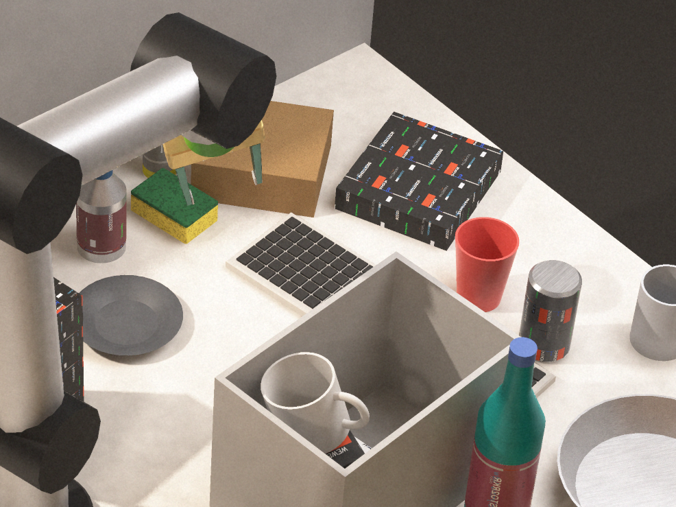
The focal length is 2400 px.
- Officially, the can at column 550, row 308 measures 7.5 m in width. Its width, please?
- Roughly 0.07 m. The 7.5 m figure must have the wrong number or unit.
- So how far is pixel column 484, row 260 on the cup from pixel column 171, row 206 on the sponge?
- About 0.43 m
